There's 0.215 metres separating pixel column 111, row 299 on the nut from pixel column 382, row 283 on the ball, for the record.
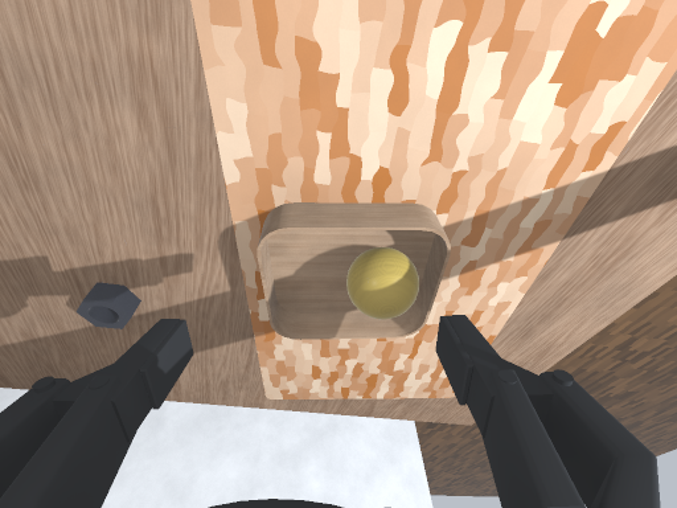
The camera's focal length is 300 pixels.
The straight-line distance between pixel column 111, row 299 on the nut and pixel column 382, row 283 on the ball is 0.215 metres.
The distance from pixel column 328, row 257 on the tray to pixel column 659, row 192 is 0.242 metres.
